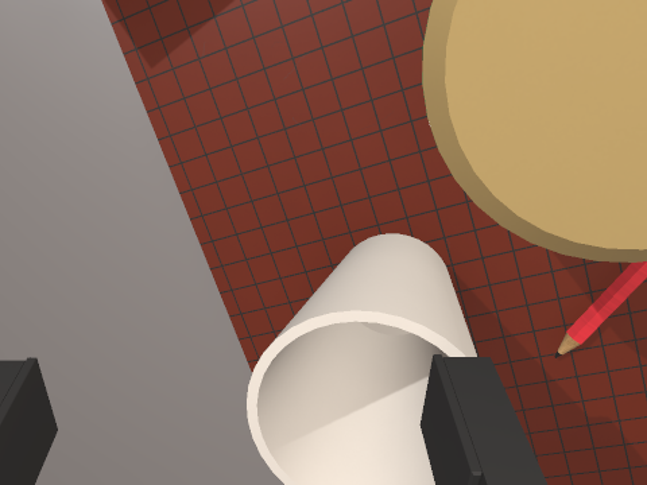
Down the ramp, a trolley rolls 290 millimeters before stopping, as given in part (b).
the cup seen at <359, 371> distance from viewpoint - 212 millimeters
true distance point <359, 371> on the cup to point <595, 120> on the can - 138 millimeters
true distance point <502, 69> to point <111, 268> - 210 millimeters
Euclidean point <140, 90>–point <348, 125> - 85 millimeters
